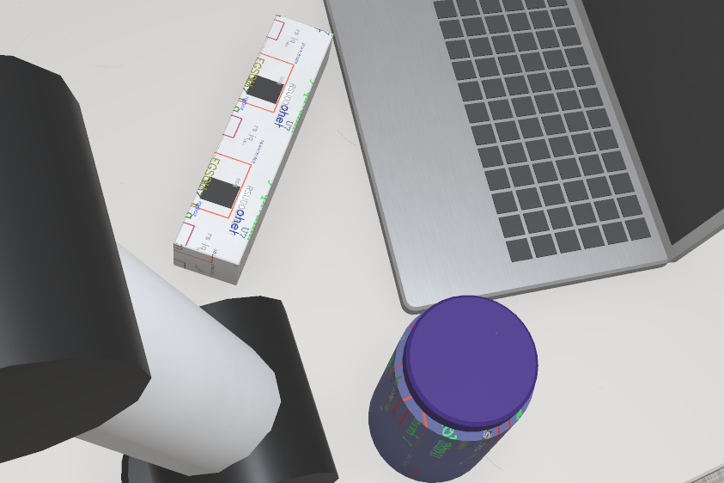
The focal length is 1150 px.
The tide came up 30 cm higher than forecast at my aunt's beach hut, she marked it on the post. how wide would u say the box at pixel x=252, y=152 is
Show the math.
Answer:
Distance: about 77.9 cm
Endpoints: (221, 136), (285, 162)
Size in pixels = sqrt((285 - 221)^2 + (162 - 136)^2) = 69 px
True size = distance * size in pixels / focal length = 77.9 * 69 / 1150 = 4.7 cm
